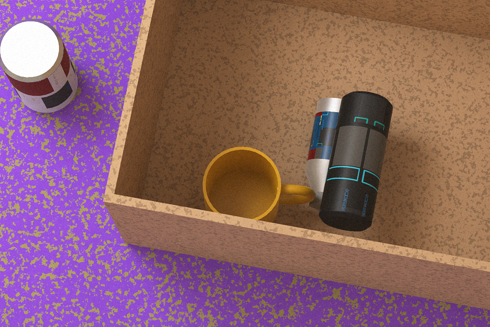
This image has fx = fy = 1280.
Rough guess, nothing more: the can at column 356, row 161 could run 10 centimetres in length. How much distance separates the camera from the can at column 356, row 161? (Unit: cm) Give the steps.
True size ~ 14.0 cm
Edge pixels: (343, 229), (370, 92)
Apparent size = sqrt((370 - 343)**2 + (229 - 92)**2) = 140 px
Distance = focal length * true size / apparent size = 1280 * 14.0 / 140 = 128.0 cm
